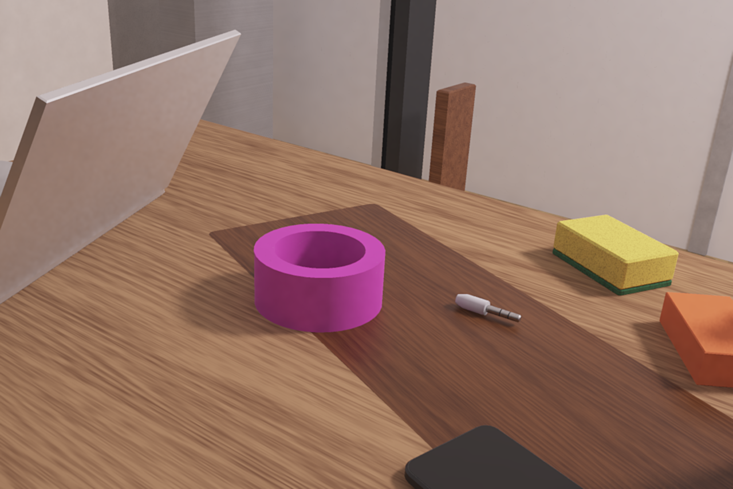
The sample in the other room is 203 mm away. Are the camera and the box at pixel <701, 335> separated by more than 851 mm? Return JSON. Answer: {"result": false}
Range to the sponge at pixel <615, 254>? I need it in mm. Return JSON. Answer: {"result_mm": 691}
